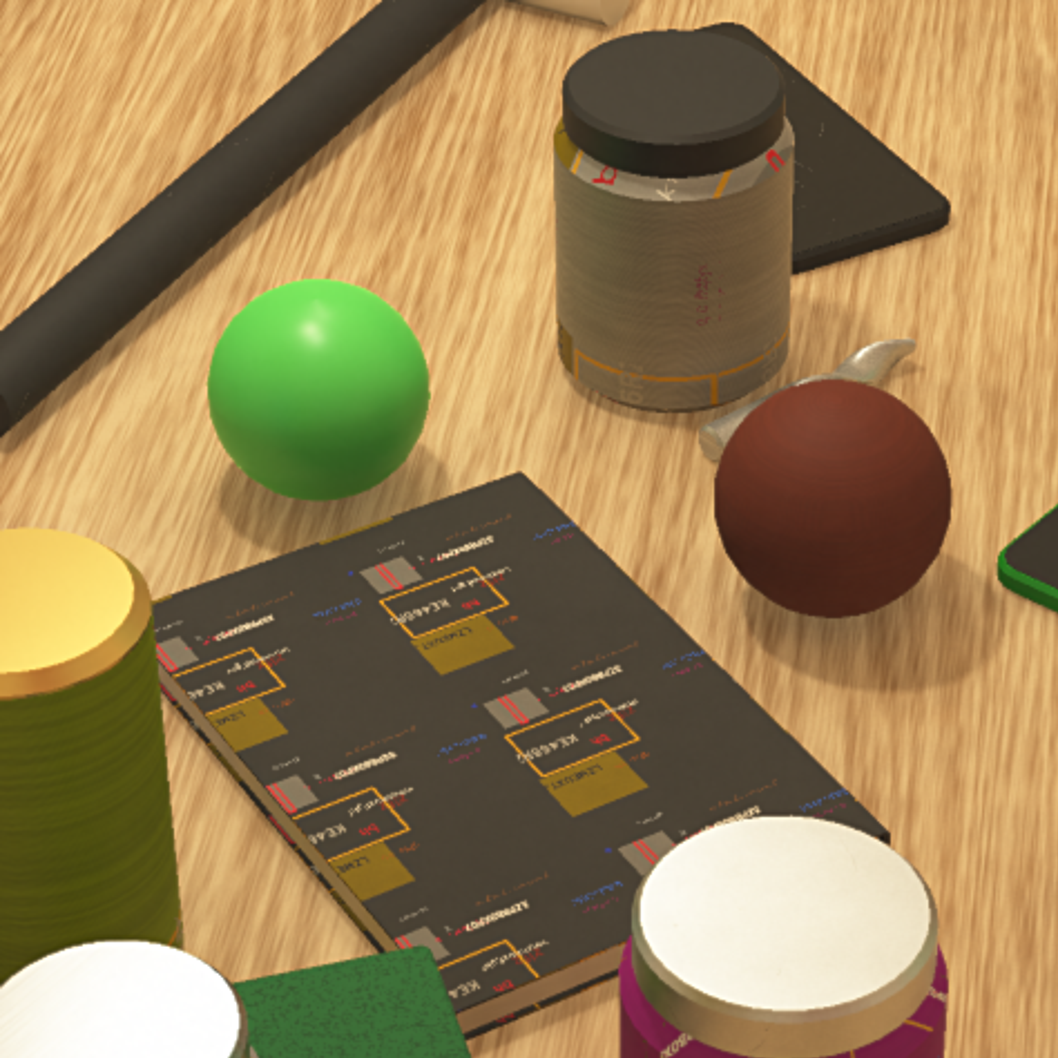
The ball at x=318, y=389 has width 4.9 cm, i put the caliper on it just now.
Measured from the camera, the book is 82.6 cm away.
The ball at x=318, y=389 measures 4.9 cm across.
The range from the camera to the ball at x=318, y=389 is 87.4 cm.
